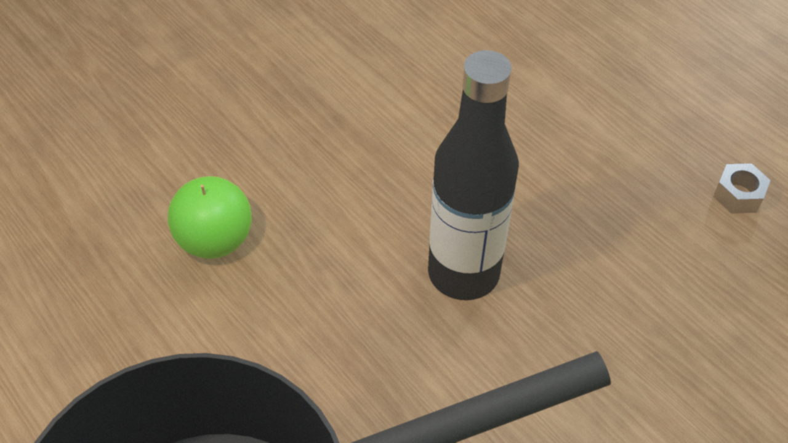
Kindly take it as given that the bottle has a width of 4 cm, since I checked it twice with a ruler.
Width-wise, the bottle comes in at 4 cm.
